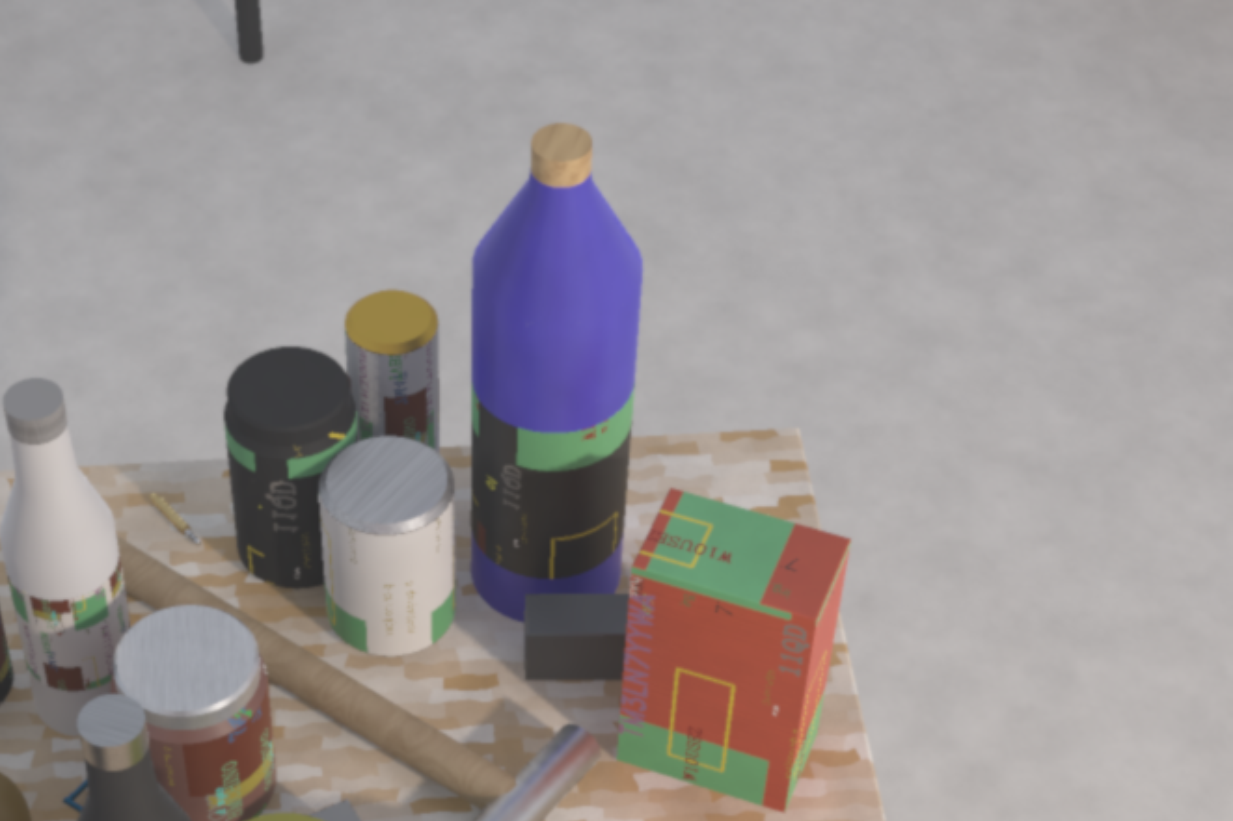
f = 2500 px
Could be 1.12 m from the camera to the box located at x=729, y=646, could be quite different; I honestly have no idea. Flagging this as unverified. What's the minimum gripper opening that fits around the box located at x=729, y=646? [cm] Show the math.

Depth ≈ 128.1 cm
Edges: (628, 622), (825, 677)
Span in pixels = √((825 - 628)² + (677 - 622)²) = 205 px
Real span = depth × span in pixels / focal length = 128.1 × 205 / 2500 = 10.5 cm
